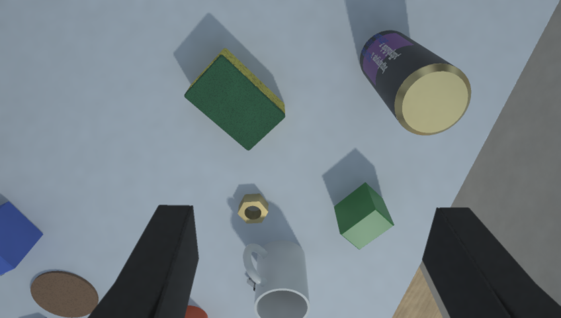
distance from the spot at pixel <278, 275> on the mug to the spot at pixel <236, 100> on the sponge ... 21.2 cm
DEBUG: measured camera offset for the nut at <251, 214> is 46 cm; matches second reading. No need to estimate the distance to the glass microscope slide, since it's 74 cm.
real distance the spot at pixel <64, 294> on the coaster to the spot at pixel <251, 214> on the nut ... 30.8 cm
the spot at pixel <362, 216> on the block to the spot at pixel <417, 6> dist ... 21.9 cm
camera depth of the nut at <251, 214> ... 46 cm
